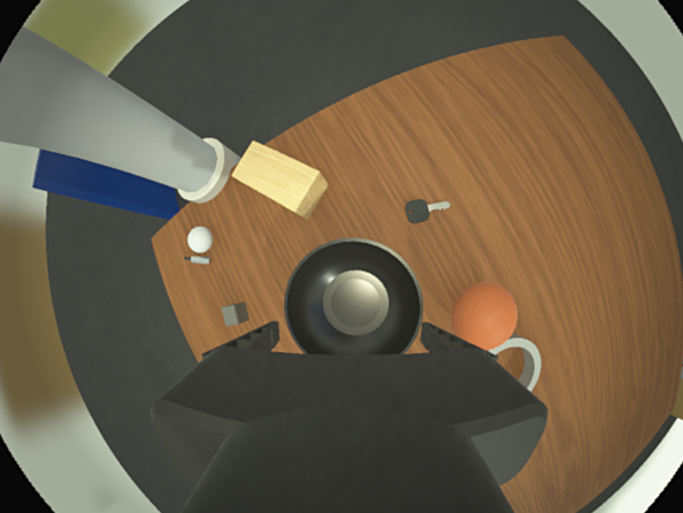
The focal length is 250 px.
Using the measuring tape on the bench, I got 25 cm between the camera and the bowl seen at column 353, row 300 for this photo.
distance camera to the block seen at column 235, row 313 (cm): 24.8
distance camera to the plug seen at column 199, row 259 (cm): 27.6
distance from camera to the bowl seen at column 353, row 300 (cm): 25
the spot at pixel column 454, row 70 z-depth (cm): 24.1
